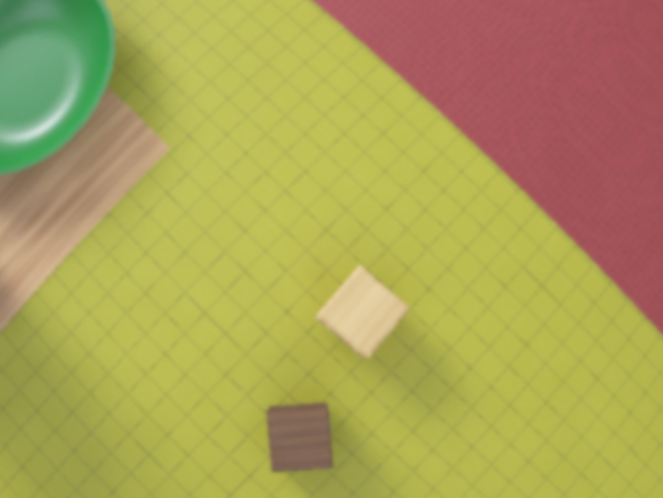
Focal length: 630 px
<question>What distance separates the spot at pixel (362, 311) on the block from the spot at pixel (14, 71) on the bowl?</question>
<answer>The Euclidean distance from the spot at pixel (362, 311) on the block to the spot at pixel (14, 71) on the bowl measures 9.2 in.</answer>
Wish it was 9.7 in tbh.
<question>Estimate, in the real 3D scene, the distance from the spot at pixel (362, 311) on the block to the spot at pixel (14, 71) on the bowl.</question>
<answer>A string stretched from the spot at pixel (362, 311) on the block to the spot at pixel (14, 71) on the bowl would measure 9.2 in.</answer>
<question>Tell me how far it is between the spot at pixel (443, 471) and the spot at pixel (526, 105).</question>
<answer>Measured point to point, the spot at pixel (443, 471) and the spot at pixel (526, 105) are 33.3 in apart.</answer>
